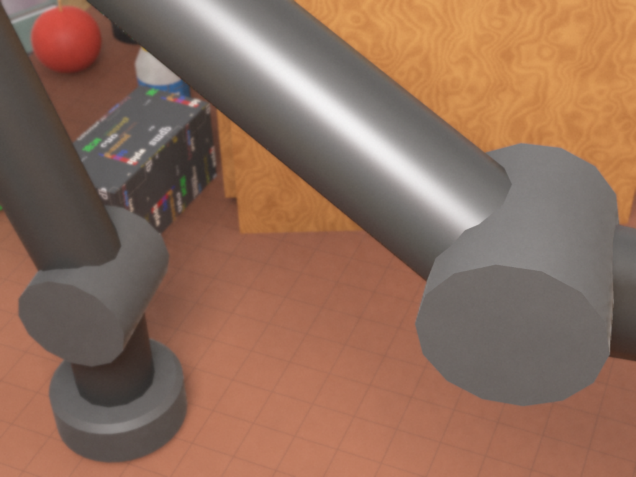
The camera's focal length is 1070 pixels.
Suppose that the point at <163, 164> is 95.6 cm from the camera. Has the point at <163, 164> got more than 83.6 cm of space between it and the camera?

Yep.

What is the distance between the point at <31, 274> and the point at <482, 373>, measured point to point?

I get 60.6 cm.

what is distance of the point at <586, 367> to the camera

That's 41.9 cm.

